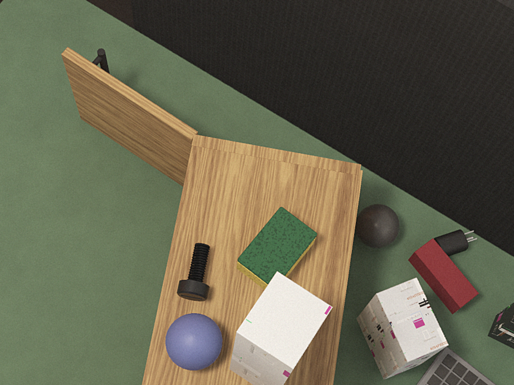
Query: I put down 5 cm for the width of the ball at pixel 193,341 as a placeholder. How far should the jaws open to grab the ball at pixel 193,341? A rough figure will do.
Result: Approx. 6 cm.
